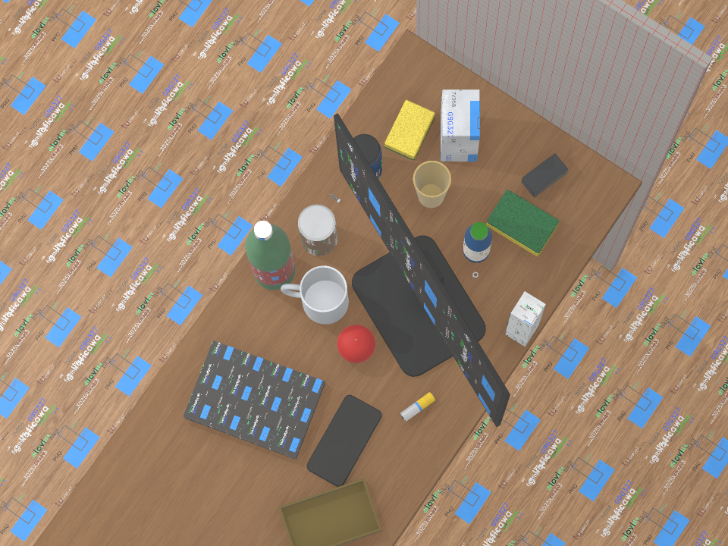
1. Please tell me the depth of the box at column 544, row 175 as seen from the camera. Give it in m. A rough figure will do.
approximately 3.6 meters
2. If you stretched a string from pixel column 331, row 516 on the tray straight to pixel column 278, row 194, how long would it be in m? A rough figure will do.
approximately 1.2 meters
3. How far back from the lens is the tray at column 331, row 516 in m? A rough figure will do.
approximately 3.5 meters
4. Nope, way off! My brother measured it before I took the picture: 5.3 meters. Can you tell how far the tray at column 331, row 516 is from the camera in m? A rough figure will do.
5.3 meters
